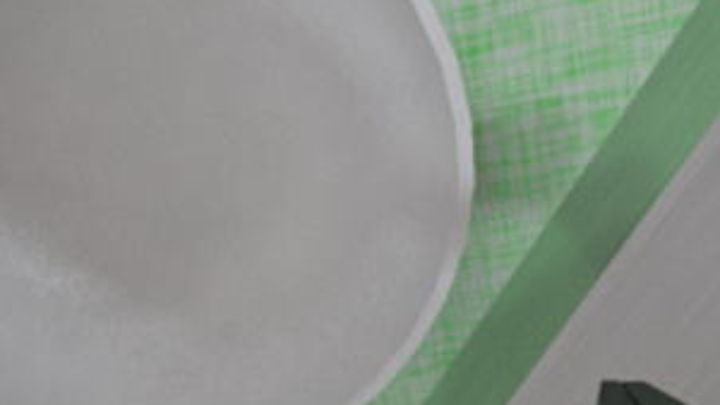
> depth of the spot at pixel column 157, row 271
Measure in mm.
I'd estimate 219 millimetres.
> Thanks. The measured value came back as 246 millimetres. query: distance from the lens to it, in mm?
I'll go with the given 246 millimetres.
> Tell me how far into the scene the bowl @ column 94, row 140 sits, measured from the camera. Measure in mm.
It's 229 millimetres away.
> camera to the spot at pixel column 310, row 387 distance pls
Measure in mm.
That's 231 millimetres.
